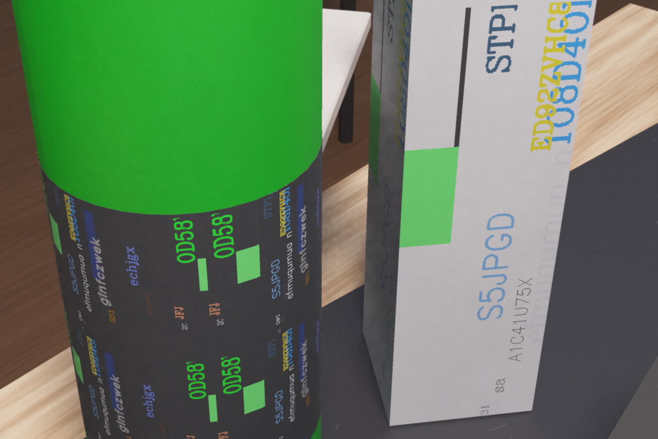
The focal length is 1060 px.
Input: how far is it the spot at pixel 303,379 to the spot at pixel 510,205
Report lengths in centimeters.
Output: In the real scene, the spot at pixel 303,379 and the spot at pixel 510,205 are separated by 10 cm, point to point.
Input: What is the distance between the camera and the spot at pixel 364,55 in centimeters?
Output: The camera sees the spot at pixel 364,55 at a depth of 233.1 cm.
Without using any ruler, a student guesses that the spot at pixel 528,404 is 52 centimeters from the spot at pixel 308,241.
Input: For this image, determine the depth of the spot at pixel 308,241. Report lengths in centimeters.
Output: The spot at pixel 308,241 is at a depth of 33.3 cm.
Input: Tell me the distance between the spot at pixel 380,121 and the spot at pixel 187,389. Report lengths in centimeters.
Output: Taking depth into account, the spot at pixel 380,121 and the spot at pixel 187,389 are 13.4 cm apart.
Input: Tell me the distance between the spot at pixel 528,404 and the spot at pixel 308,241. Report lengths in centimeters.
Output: The 3D distance between the spot at pixel 528,404 and the spot at pixel 308,241 comes to 16.4 cm.
